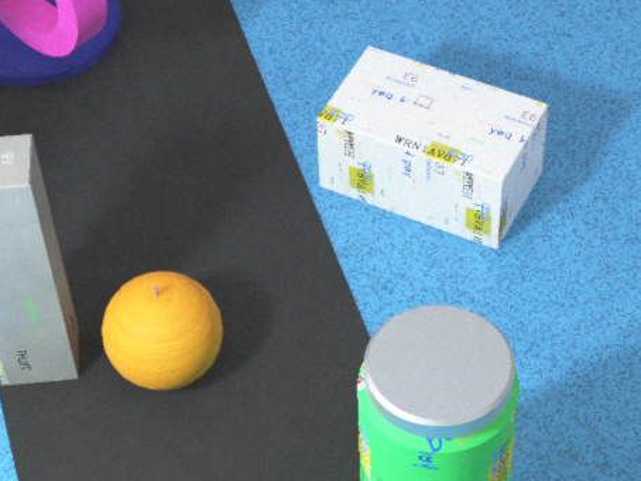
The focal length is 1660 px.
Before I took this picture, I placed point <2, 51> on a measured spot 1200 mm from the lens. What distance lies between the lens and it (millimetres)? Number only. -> 1200
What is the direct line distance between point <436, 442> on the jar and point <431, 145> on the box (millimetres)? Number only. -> 285
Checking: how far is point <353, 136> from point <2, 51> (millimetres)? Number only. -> 290
